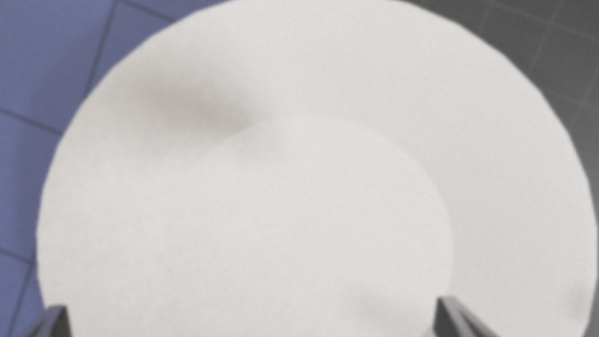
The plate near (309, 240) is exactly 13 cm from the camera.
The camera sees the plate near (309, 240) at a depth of 13 cm.
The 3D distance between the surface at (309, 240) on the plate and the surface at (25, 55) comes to 8 cm.
